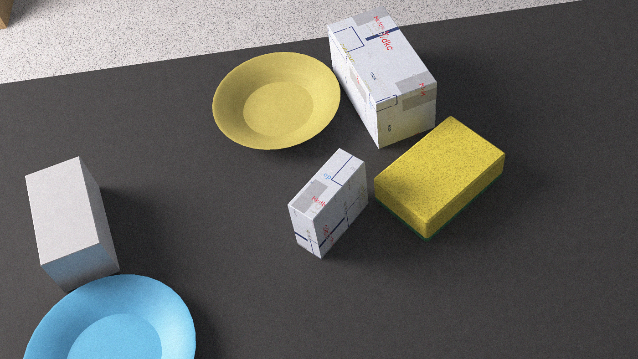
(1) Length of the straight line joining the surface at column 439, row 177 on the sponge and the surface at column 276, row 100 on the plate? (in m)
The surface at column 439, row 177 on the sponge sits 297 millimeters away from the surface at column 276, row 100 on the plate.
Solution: 0.297 meters.
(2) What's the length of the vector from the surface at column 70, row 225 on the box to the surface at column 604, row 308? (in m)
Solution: 0.655 meters.
